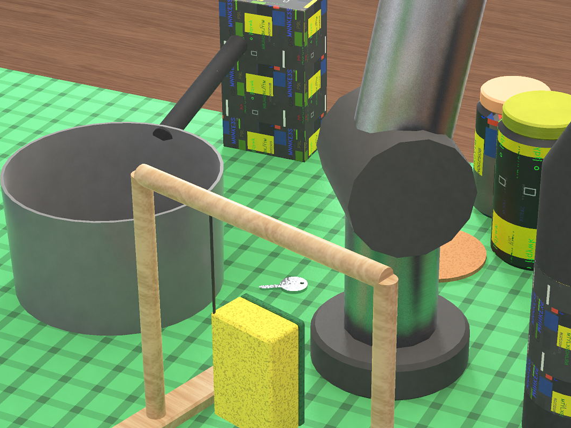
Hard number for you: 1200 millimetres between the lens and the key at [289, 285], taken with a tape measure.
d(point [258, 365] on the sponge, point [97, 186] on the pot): 368 millimetres
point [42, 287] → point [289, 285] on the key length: 192 millimetres
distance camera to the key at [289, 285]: 1200 millimetres
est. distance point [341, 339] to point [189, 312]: 138 millimetres
